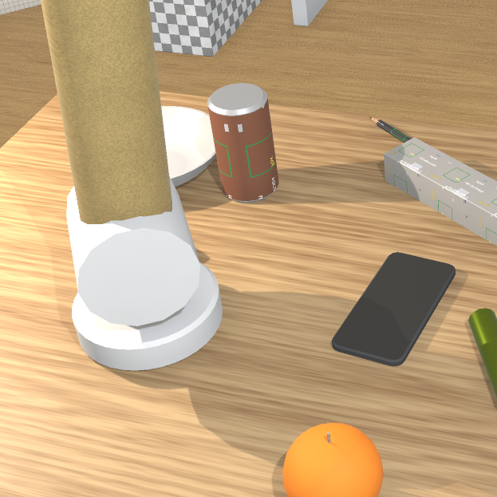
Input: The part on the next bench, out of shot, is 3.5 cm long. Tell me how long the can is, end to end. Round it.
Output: It measures roughly 13 cm.
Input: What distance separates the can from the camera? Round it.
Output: It's about 115 cm away.
